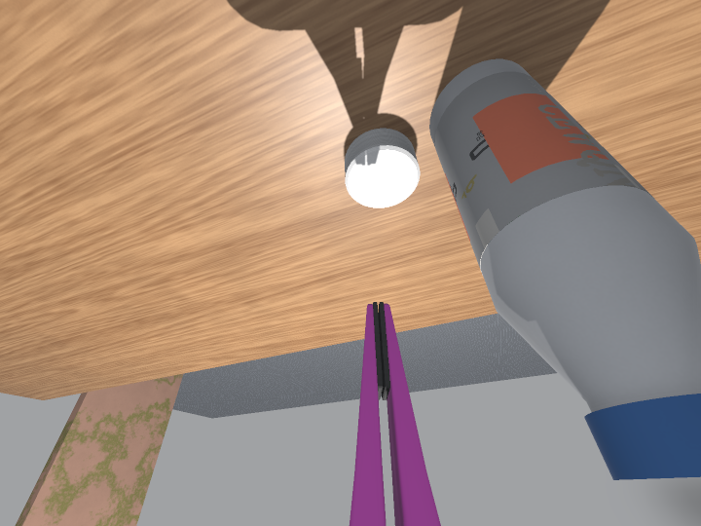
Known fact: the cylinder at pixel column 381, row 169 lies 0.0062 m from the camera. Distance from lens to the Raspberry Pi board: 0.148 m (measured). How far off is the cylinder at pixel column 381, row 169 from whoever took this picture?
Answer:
Roughly 0.158 m. The 0.0062 m figure must have the wrong number or unit.
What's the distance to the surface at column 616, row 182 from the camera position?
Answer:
0.08 m
